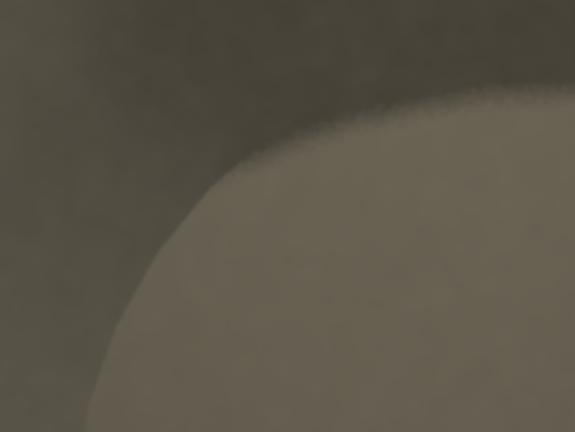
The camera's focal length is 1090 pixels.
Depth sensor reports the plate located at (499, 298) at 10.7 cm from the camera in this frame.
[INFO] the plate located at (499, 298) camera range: 10.7 cm.
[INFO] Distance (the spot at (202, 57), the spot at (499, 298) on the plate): 3.7 cm.
